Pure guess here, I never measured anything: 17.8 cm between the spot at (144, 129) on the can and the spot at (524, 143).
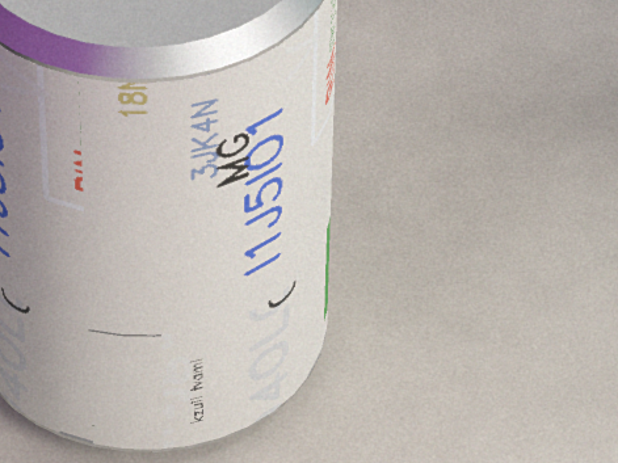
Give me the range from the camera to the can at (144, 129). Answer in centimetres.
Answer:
63.4 cm.
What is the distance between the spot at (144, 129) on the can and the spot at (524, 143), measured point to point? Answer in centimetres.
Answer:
15.5 cm.
